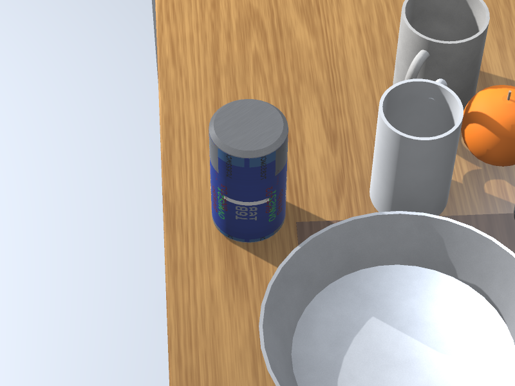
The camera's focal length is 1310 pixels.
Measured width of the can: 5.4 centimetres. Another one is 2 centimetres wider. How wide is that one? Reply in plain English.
That would be 7.4 centimetres.
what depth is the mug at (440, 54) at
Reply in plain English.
Depth: 100 centimetres.
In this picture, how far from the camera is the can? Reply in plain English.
It's 90.4 centimetres away.
